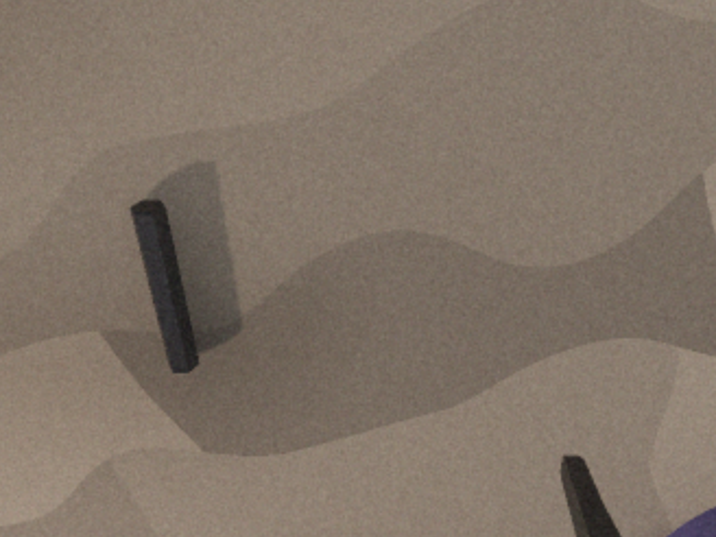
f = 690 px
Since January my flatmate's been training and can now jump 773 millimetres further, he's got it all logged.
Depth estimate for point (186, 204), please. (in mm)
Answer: It's 180 millimeters away.
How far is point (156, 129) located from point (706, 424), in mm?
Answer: About 190 millimeters.
